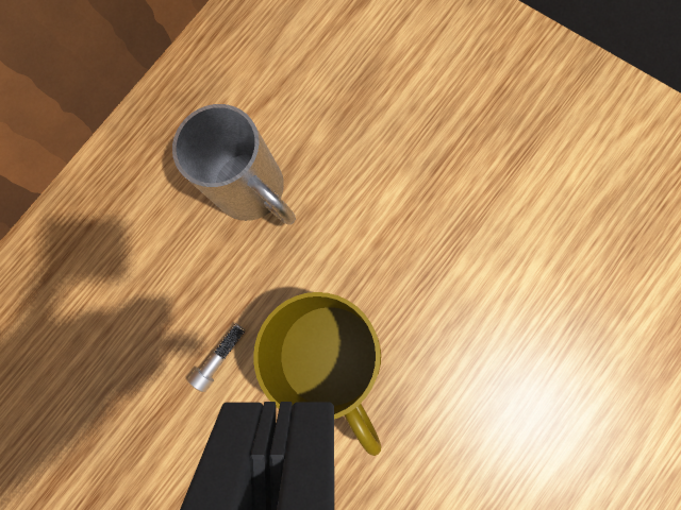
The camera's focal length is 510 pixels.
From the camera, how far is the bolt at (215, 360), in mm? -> Maybe 418 mm.
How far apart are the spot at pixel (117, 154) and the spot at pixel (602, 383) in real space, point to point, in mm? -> Roughly 468 mm.
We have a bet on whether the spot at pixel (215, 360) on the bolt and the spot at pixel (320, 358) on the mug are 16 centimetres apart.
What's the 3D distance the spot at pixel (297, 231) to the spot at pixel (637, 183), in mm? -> Just about 294 mm.
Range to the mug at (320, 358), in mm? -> 421 mm.
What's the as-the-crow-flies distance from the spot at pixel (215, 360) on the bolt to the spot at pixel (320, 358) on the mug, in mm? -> Close to 87 mm.
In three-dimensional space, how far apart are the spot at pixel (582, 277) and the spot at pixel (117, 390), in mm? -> That's roughly 403 mm.
